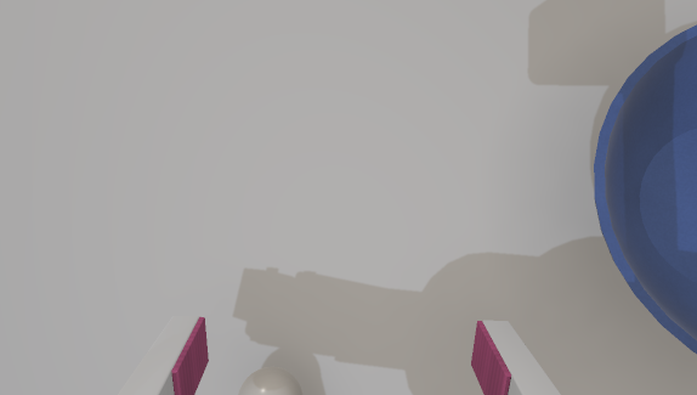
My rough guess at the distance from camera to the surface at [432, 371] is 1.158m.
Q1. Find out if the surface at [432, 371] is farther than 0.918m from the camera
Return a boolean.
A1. False

